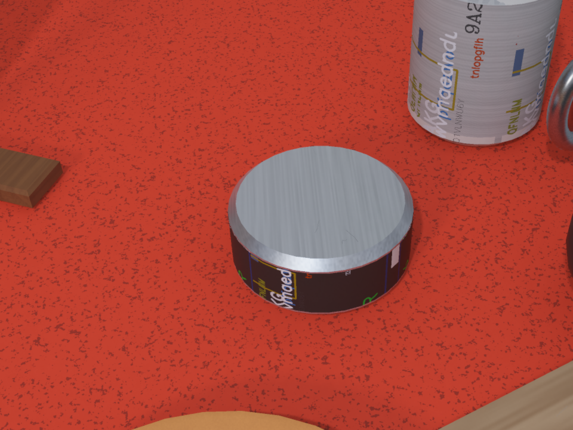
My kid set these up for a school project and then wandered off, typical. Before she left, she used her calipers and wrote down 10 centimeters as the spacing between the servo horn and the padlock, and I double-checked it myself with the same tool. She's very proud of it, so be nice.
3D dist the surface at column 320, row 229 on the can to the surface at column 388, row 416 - 9 centimeters
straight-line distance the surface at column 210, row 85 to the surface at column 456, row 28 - 17 centimeters
